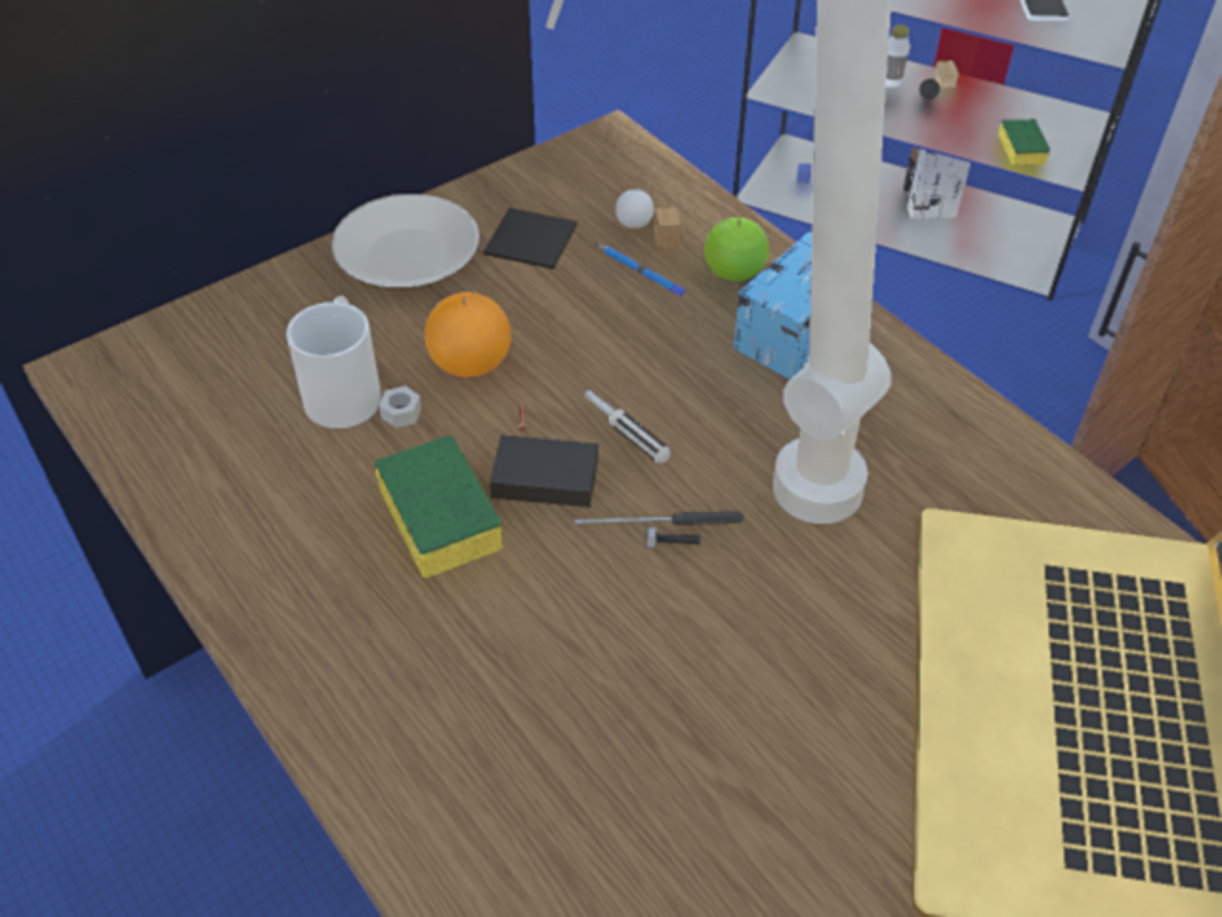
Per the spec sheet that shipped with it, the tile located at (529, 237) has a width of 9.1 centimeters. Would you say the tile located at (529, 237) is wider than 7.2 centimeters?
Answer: Yes.
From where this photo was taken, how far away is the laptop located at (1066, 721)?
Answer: About 119.3 centimeters.
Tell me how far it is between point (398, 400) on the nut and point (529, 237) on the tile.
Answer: About 32.5 centimeters.
